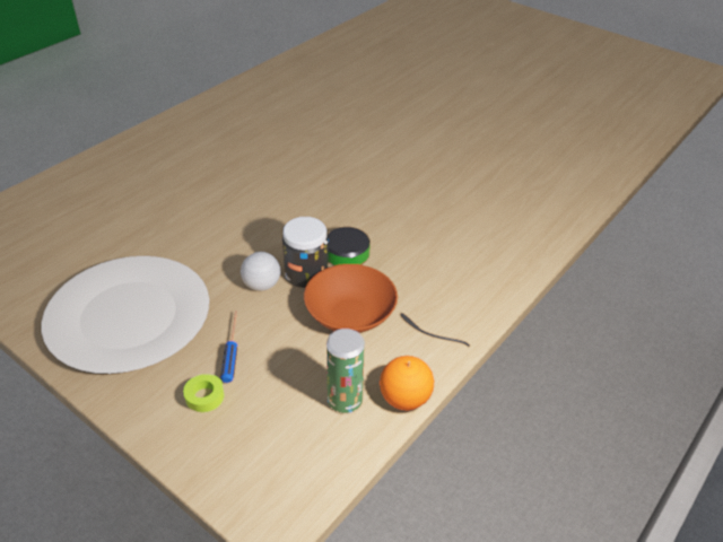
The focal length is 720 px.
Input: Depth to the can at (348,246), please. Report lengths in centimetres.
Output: 128.8
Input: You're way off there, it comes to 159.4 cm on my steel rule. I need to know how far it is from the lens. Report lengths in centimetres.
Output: 159.4
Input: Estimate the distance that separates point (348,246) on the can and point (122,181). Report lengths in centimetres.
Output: 65.2
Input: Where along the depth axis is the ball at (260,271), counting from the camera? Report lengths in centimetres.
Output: 149.2
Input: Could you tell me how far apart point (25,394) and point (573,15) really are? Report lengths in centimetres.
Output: 441
